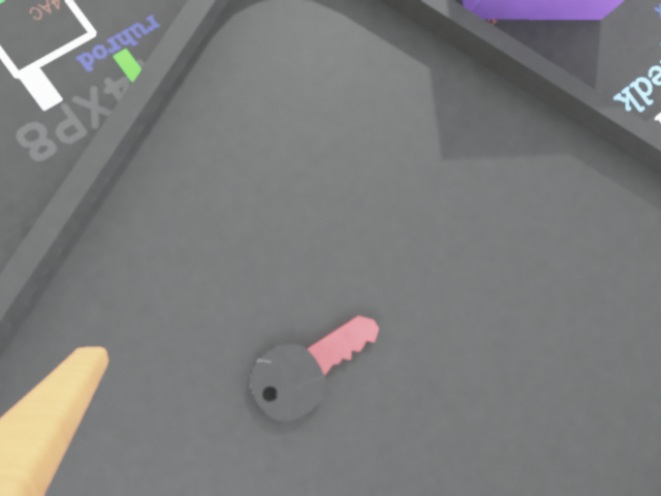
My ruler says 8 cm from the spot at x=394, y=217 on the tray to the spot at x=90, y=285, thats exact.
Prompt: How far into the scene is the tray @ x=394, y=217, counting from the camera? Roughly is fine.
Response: 16 cm

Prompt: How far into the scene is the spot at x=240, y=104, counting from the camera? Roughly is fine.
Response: 16 cm

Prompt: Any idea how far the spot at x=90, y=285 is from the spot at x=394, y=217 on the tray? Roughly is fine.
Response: 8 cm

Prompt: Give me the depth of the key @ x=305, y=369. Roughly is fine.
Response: 15 cm

